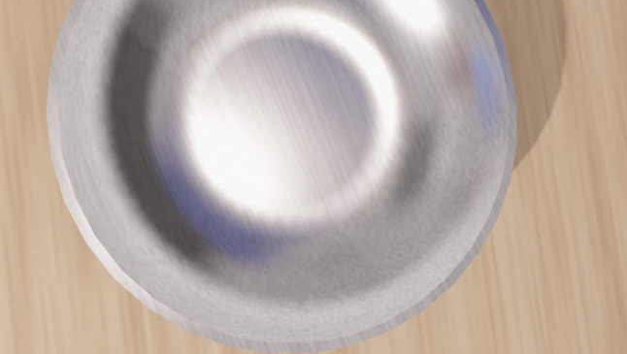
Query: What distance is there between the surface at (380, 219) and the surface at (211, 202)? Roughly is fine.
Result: 6 cm
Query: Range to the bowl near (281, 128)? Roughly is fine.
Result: 21 cm
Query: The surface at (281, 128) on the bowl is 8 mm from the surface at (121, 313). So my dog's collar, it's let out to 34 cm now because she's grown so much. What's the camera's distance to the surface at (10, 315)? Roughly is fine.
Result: 19 cm
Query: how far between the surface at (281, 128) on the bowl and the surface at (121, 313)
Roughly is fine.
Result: That 8 mm doesn't fit this picture. I'd estimate 8 cm.
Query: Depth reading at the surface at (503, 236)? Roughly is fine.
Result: 23 cm
